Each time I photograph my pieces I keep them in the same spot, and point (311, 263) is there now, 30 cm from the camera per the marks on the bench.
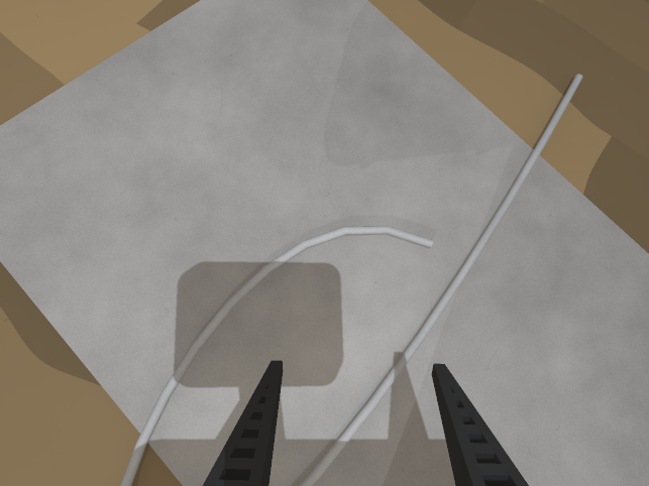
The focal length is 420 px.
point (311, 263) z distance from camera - 30 cm
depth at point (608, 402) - 29 cm
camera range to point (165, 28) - 34 cm
